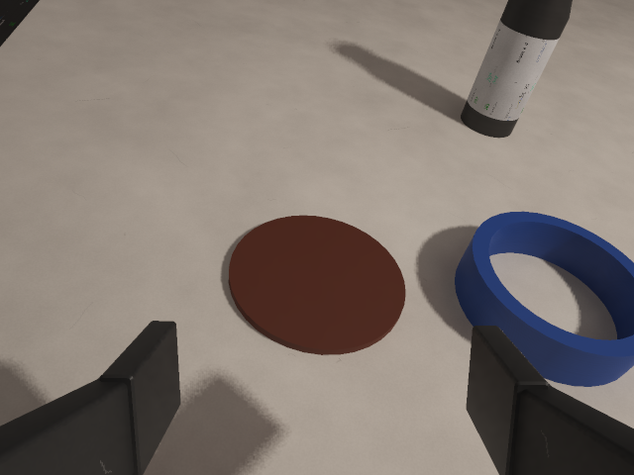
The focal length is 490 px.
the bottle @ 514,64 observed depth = 34.1 cm
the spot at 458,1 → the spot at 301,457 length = 64 cm
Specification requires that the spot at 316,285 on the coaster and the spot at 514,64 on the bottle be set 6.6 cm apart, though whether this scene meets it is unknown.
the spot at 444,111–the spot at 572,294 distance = 19.3 cm
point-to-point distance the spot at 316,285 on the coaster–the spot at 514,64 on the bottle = 22.8 cm
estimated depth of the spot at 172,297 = 21.5 cm
